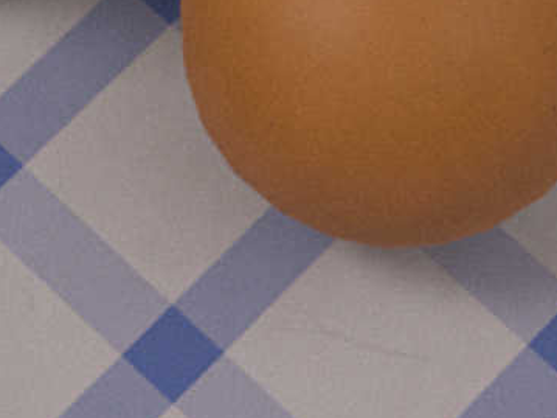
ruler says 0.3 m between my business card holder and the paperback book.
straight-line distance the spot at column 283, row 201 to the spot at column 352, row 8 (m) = 0.04
